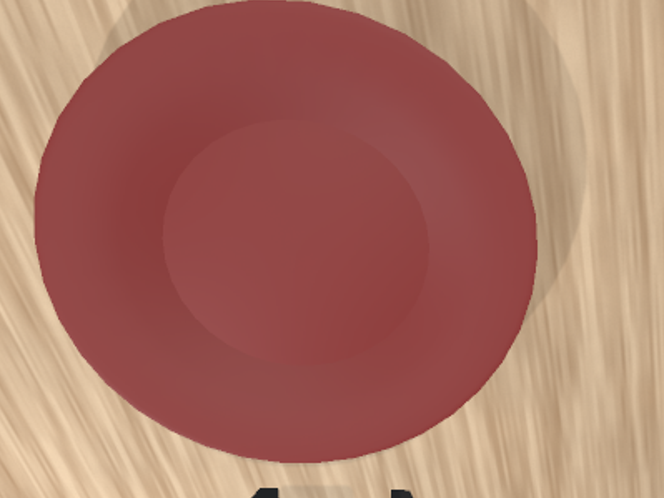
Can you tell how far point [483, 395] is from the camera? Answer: 27 centimeters.
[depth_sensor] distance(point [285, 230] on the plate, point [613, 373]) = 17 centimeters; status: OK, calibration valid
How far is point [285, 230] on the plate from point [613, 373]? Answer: 17 centimeters.
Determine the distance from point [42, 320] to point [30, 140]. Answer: 8.2 centimeters.
